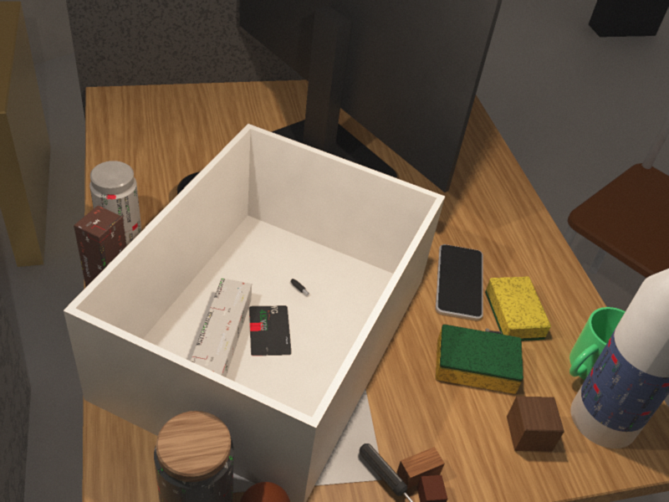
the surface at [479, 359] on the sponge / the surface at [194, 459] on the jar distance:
418mm
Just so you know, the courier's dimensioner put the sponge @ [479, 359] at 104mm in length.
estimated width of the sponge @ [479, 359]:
70mm
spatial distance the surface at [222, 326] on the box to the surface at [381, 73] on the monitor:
395mm
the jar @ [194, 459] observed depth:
669mm
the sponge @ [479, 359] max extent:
104mm
